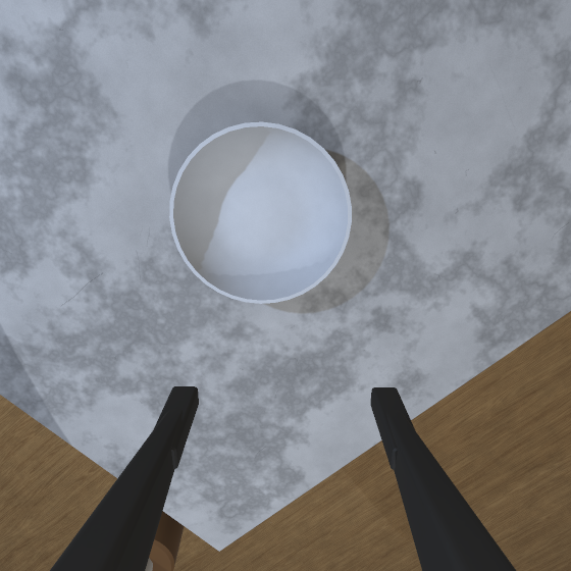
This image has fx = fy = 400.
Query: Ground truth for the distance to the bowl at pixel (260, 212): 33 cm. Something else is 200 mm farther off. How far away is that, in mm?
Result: 530 mm
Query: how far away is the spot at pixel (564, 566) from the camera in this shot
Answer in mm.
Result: approximately 1543 mm
